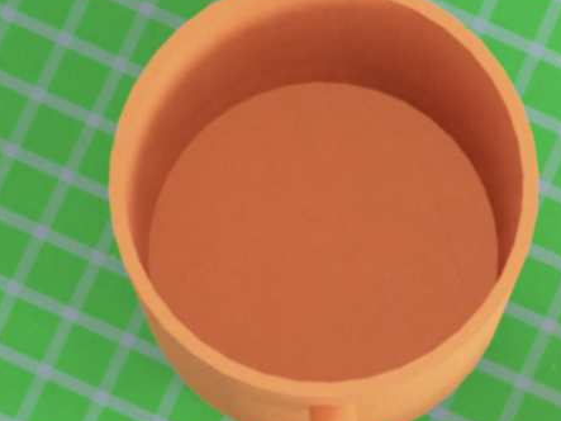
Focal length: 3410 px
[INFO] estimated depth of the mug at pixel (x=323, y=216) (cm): 81
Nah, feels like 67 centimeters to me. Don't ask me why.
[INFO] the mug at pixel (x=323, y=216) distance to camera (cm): 81
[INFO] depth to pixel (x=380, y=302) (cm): 81
